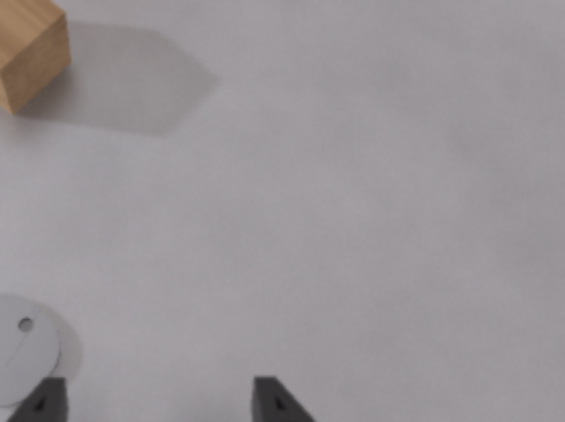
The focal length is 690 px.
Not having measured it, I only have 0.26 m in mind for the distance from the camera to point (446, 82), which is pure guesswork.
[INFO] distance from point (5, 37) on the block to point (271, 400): 0.12 m.
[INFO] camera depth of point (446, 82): 0.23 m.
